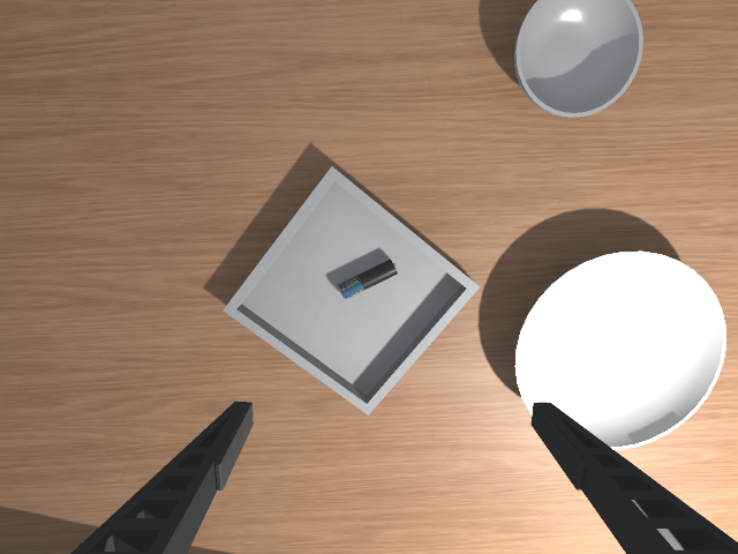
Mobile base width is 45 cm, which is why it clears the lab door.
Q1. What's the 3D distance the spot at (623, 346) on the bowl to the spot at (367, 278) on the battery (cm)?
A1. 24.1 cm

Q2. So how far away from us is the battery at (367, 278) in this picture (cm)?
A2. 33.8 cm

